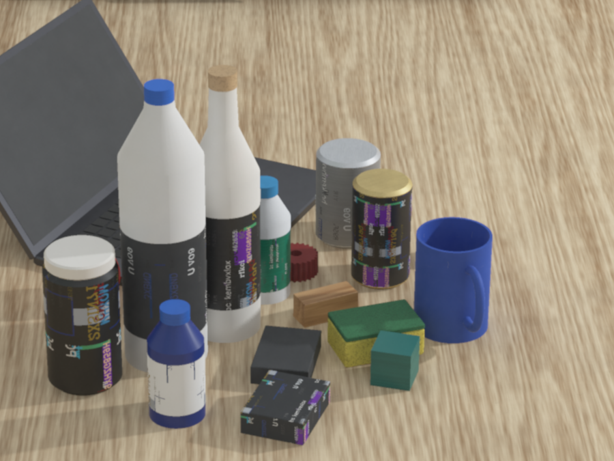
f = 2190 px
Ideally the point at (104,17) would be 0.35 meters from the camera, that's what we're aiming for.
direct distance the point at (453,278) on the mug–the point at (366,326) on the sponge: 0.1 meters.
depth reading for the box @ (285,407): 2.19 meters.
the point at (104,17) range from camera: 3.14 meters.
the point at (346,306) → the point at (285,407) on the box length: 0.23 meters.
